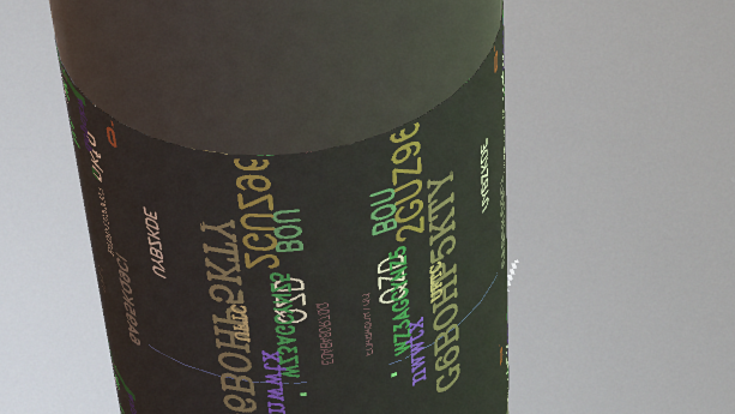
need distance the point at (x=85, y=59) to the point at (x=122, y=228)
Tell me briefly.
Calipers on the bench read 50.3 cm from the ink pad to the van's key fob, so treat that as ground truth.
Estimated: 2.8 cm.
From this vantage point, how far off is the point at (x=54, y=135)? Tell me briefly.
Close to 48.9 cm.
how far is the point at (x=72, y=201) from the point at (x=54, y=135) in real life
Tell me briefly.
roughly 2.1 cm
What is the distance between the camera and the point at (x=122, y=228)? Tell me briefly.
Looks like 32.8 cm.
